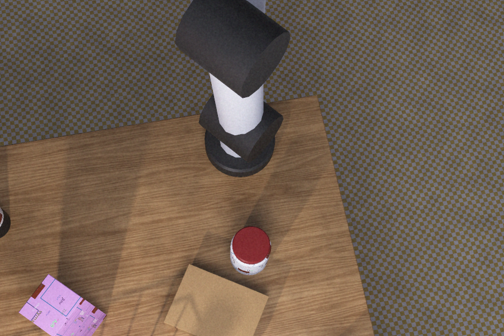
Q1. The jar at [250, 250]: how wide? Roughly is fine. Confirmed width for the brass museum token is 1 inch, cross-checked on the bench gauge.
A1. 3 inches

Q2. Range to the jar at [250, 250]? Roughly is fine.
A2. 43 inches

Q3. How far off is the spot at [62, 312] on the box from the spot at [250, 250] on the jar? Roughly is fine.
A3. 13 inches

